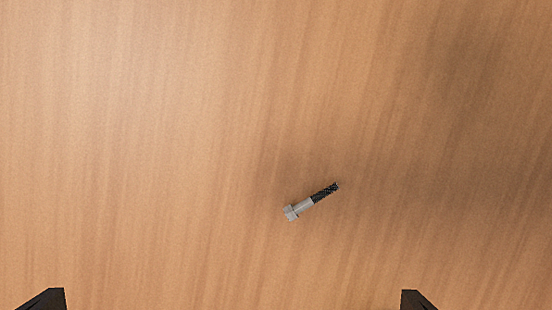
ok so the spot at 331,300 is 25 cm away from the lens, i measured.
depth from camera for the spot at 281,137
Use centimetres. 21.9 cm
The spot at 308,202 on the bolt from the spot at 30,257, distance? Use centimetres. 18.5 cm
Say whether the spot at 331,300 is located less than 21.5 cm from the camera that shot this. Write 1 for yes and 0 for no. 0
